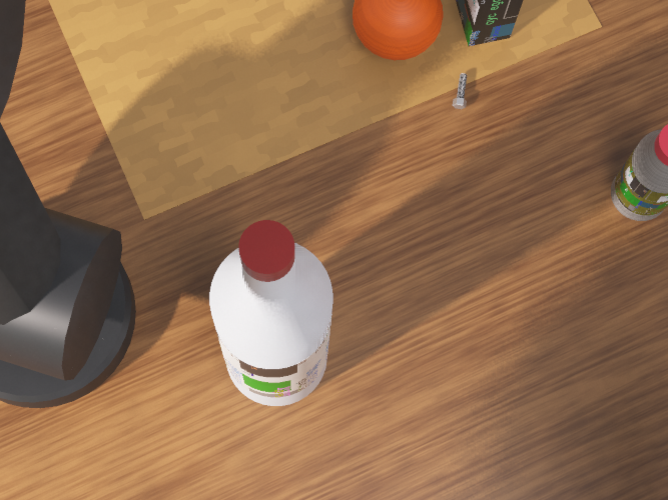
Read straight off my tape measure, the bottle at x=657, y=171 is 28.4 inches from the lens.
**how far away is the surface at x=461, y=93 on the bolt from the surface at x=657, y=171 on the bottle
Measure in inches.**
5.3 inches

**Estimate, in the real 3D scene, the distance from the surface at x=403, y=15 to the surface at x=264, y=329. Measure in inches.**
I get 9.8 inches.

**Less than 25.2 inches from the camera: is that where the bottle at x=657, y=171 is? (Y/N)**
N.

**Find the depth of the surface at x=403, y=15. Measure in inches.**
30.2 inches.

